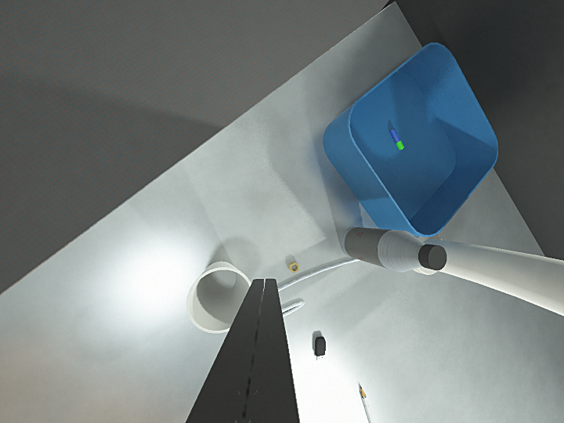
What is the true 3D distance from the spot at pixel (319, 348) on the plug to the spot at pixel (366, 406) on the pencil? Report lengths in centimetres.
15.9

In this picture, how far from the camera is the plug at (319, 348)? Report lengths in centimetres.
36.9

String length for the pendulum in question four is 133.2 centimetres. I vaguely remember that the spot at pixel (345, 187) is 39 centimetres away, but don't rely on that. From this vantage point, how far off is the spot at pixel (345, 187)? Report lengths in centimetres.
40.3

